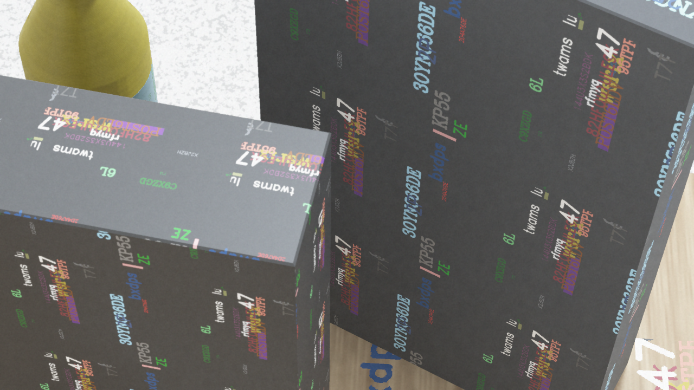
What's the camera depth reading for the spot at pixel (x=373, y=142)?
about 673 mm
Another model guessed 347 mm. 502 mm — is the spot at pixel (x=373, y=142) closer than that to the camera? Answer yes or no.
no
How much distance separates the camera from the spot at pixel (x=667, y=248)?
about 848 mm
